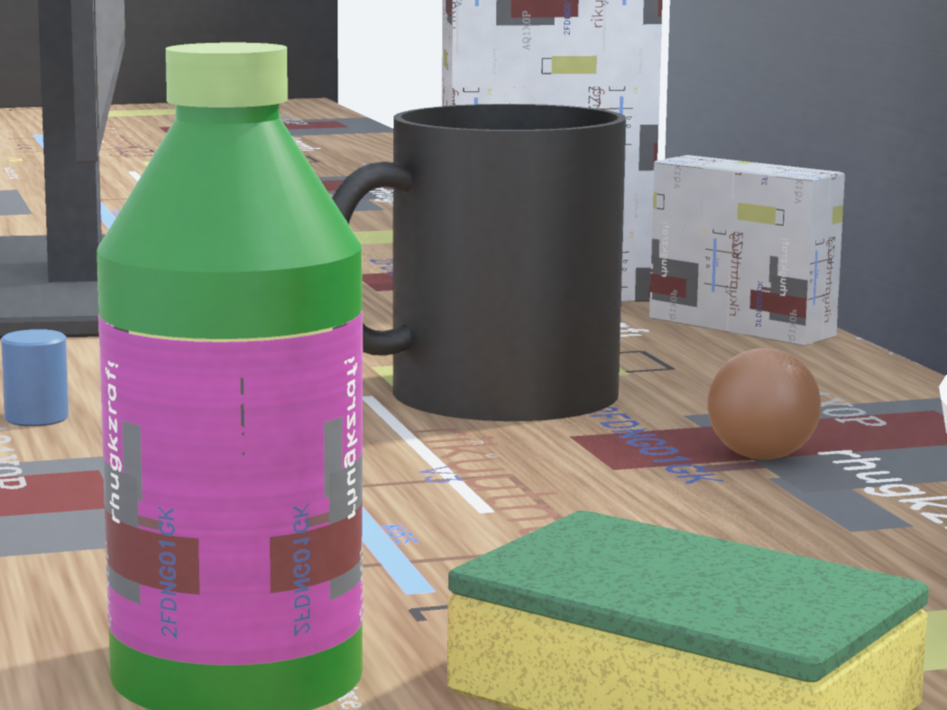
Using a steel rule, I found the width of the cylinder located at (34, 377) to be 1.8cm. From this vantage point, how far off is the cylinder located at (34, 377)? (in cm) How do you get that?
True size = 1.8 cm (given)
Endpoints: (3, 379), (67, 376)
Size in pixels = sqrt((67 - 3)**2 + (379 - 376)**2) = 64 px
Focal length ~ 2070 px
Depth = focal length * true size / size in pixels = 2070 * 1.8 / 64 = 58.2 cm
